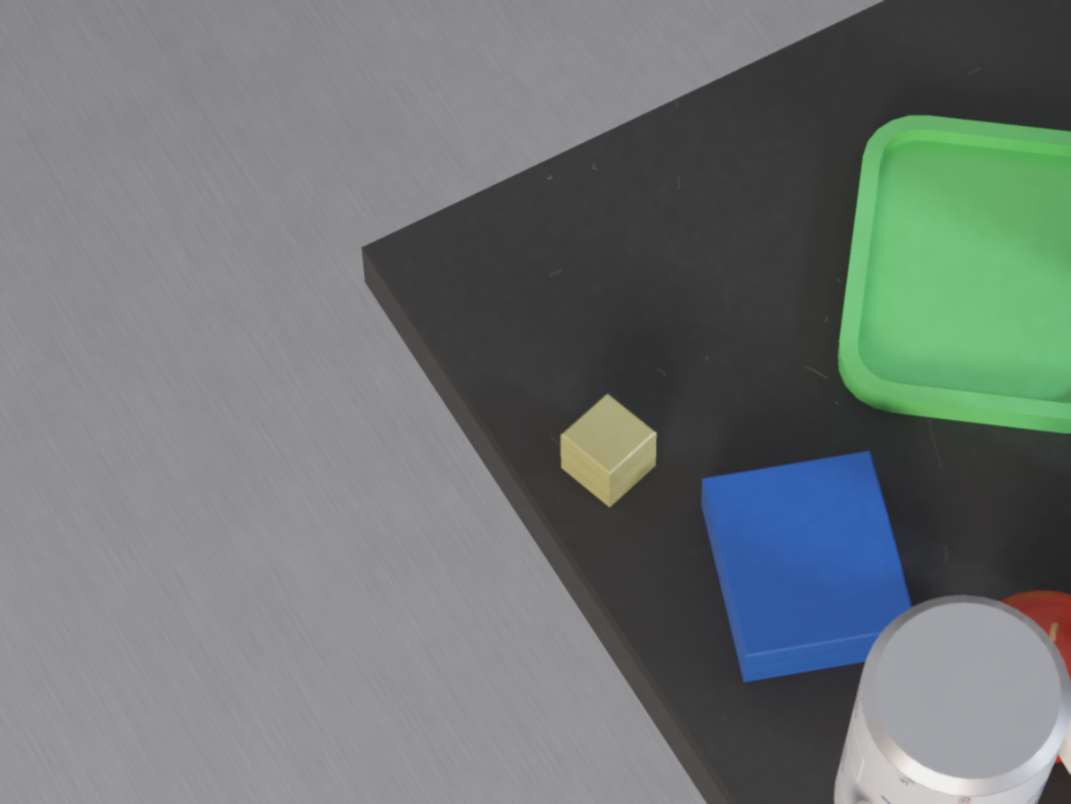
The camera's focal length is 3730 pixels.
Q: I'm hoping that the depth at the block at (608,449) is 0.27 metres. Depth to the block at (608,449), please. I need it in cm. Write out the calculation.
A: True span ~ 3.6 cm
Edges: (577, 480), (639, 419)
Apparent span = sqrt((639 - 577)**2 + (480 - 419)**2) = 87 px
Depth = focal length * true span / apparent span = 3730 * 3.6 / 87 = 154.3 cm
